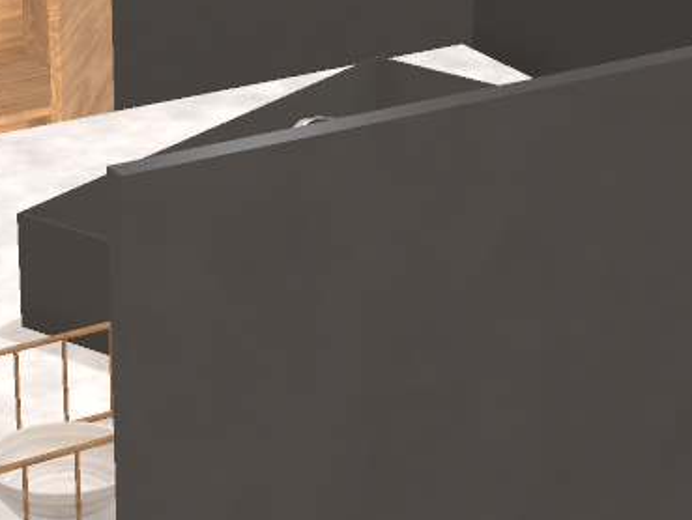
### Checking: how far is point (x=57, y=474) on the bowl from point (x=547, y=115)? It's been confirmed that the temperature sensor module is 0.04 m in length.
About 0.68 m

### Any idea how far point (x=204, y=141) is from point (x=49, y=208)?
About 0.24 m

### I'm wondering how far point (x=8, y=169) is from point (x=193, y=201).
About 1.34 m

